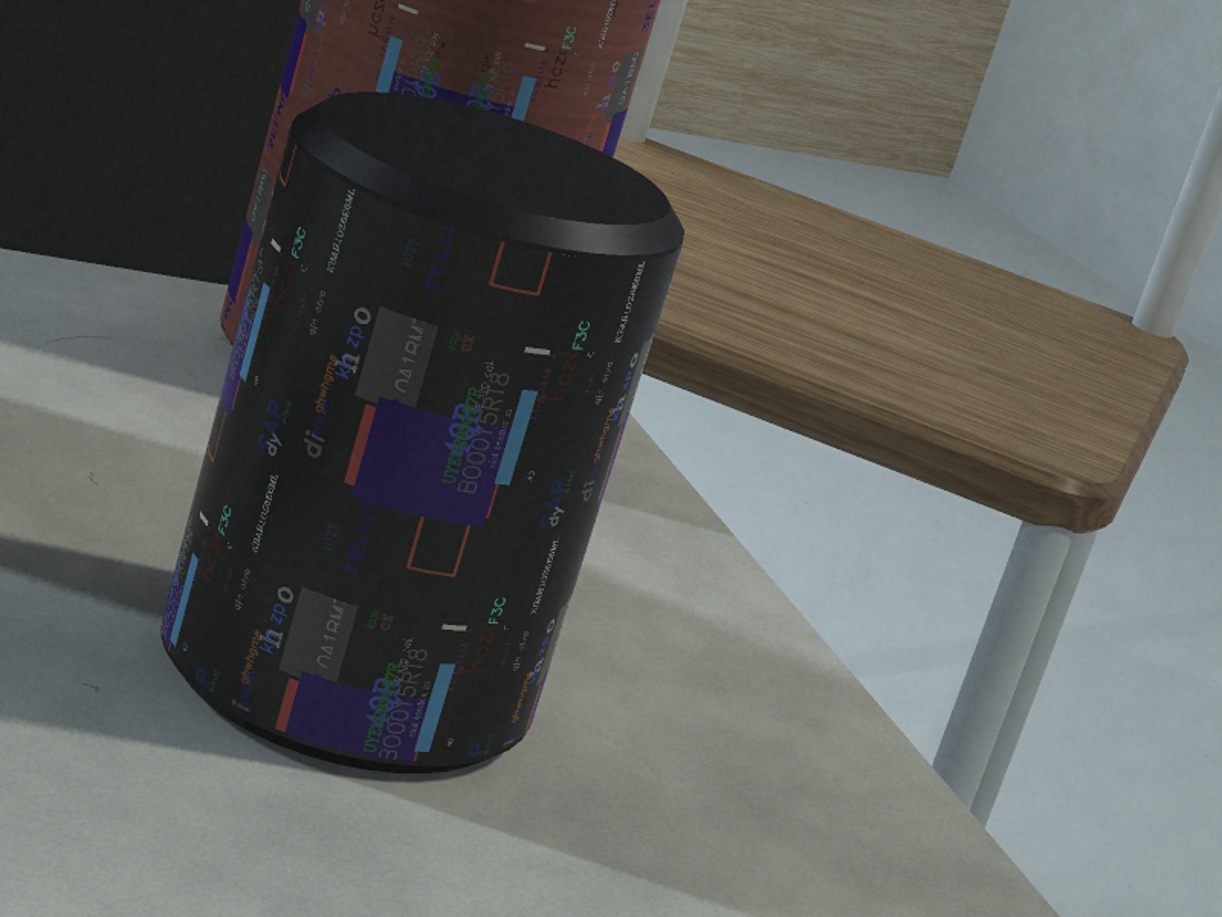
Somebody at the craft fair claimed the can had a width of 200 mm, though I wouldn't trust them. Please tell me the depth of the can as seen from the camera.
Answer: It's 484 mm away.
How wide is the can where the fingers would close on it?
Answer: Looks like 72 mm.
